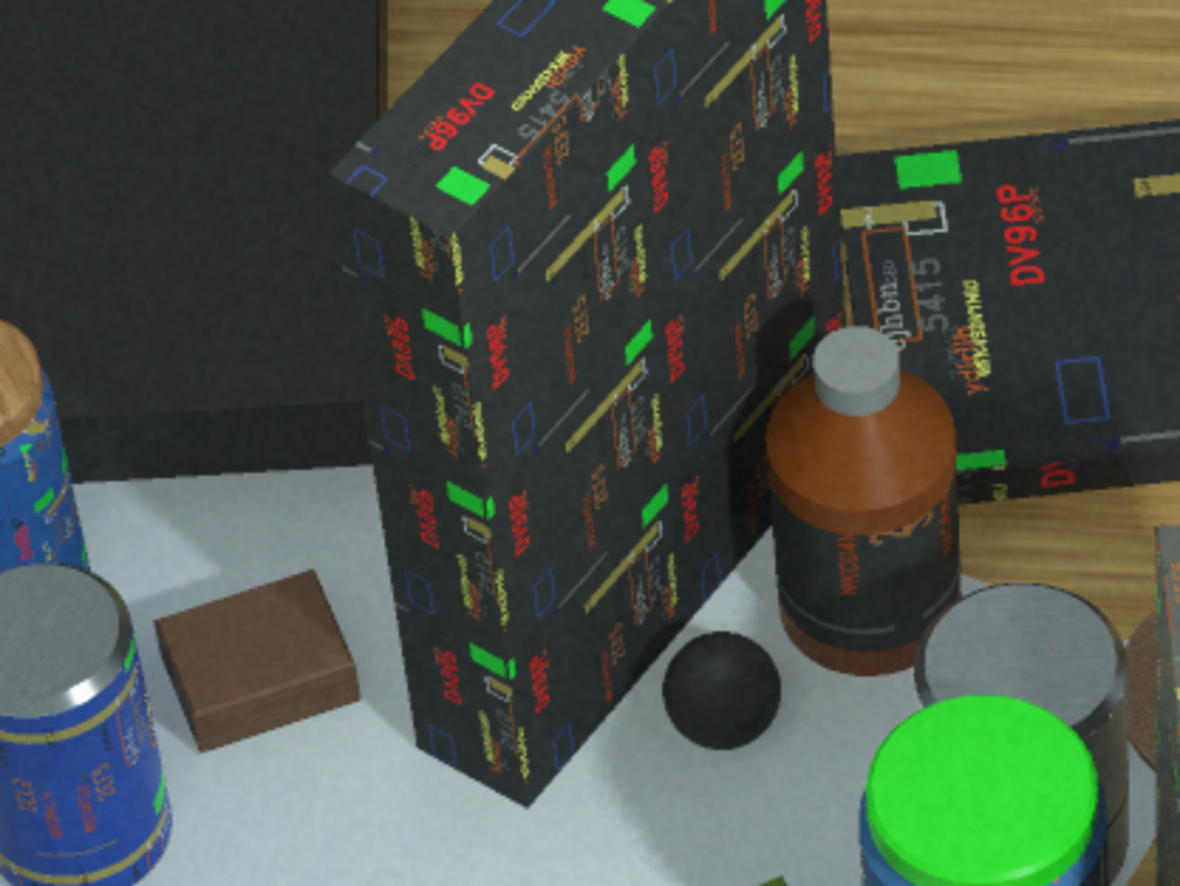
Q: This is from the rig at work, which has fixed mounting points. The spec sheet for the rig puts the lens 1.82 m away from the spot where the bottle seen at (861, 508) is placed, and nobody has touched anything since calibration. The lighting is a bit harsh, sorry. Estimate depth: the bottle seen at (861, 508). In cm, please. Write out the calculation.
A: Distance from the camera = 182.0 cm (given)
Answer: 182.0 cm
